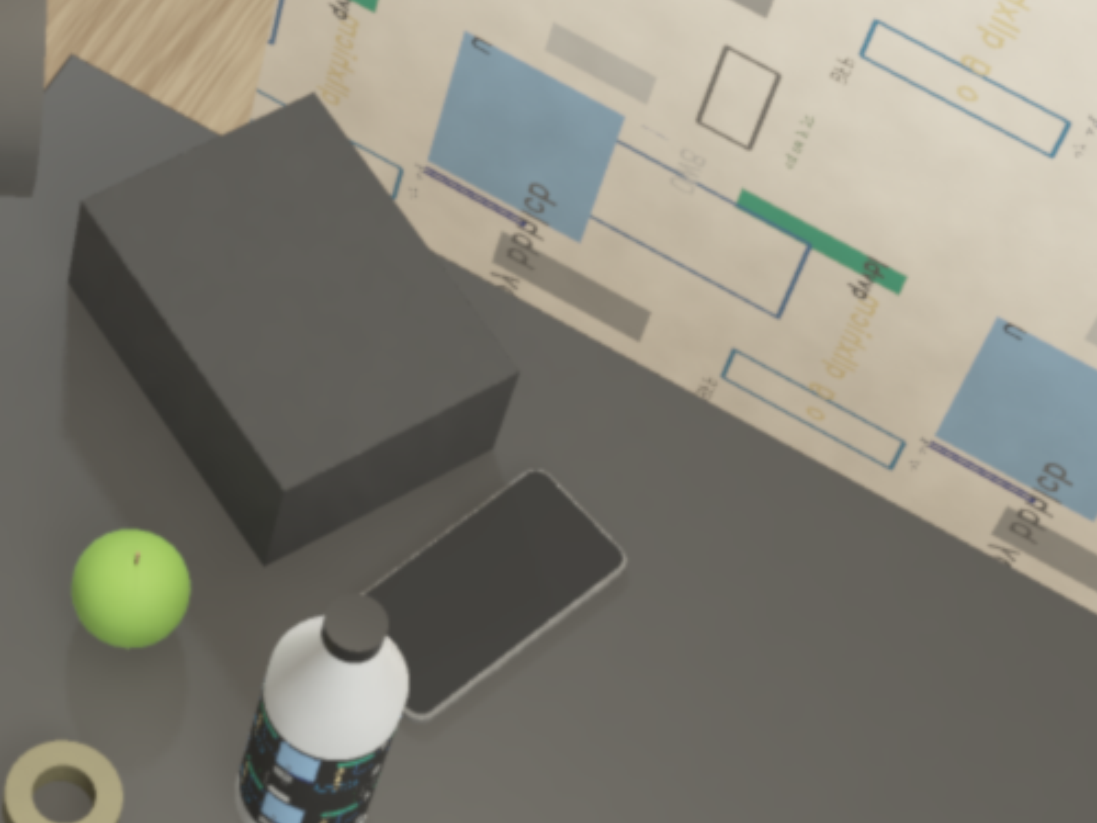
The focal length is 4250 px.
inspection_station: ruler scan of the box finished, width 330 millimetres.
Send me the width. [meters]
0.33
